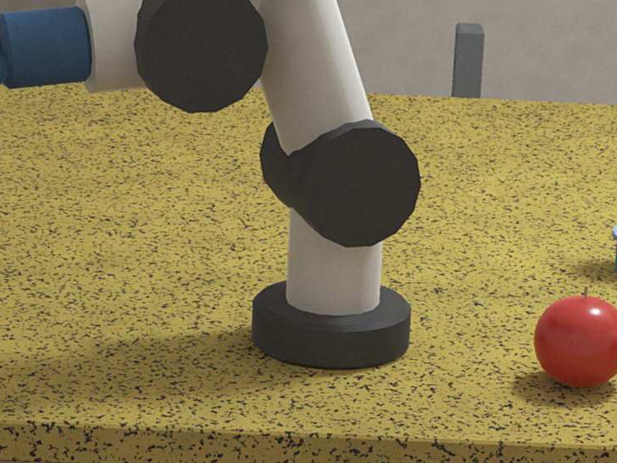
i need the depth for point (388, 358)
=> 1.73 m
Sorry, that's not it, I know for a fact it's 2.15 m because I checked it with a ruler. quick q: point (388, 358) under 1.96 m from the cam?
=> nope
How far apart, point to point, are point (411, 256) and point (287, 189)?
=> 0.38 m
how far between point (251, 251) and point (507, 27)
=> 3.71 m
